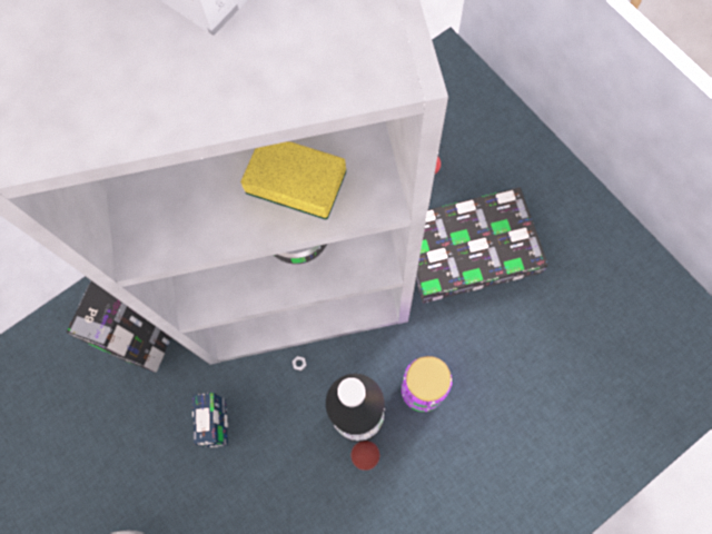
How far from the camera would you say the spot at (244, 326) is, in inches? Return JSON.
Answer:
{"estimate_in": 42.8}
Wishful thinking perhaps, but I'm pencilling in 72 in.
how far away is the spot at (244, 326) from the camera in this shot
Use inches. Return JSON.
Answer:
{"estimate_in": 42.8}
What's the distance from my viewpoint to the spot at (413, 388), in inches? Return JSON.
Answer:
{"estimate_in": 36.9}
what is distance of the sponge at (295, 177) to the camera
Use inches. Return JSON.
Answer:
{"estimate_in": 25.8}
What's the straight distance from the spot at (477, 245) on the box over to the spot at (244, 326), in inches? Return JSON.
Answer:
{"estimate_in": 15.5}
